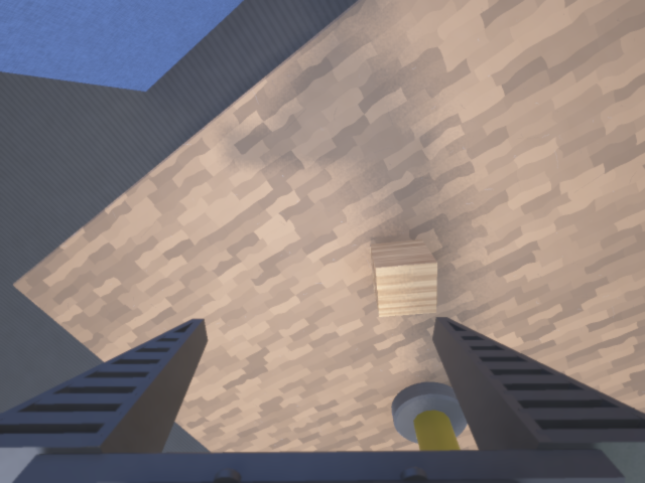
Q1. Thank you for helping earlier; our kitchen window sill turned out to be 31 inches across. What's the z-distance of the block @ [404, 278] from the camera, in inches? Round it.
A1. Approximately 10 inches

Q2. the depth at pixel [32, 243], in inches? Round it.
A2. Approximately 41 inches

